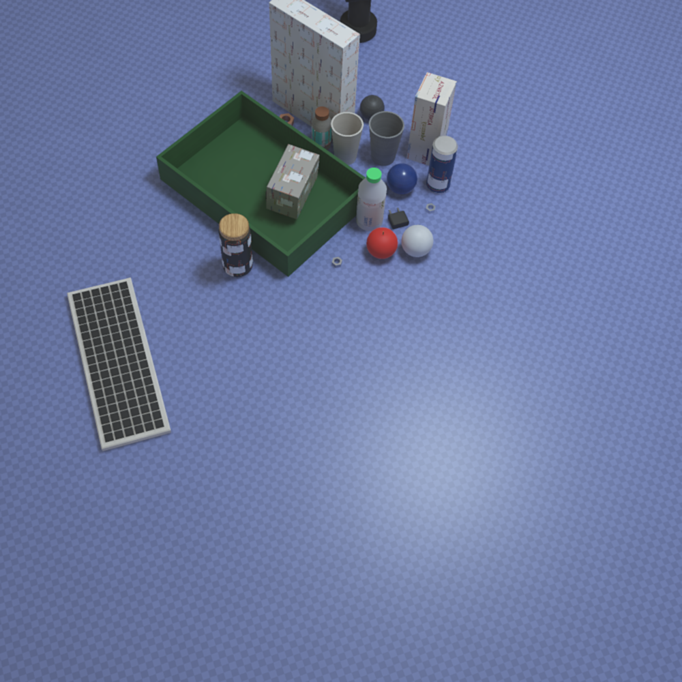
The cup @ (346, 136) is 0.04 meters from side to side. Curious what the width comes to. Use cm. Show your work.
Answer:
Actual size = 4.0 cm, as given
No estimate is needed, so the answer is 4.0 cm.
